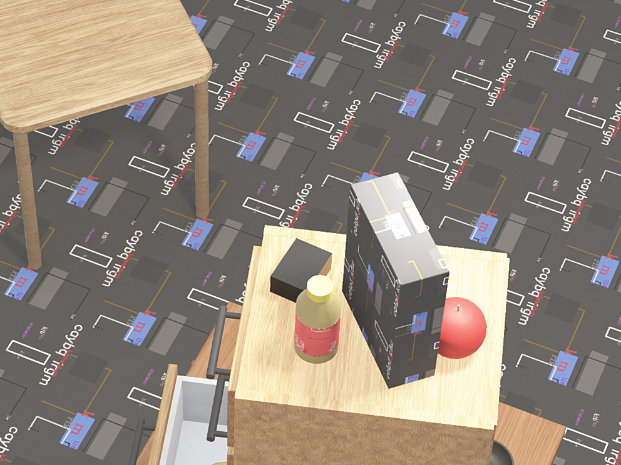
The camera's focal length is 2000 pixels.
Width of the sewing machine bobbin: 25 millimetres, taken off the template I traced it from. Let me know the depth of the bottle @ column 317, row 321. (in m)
2.33

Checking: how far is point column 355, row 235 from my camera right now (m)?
2.34

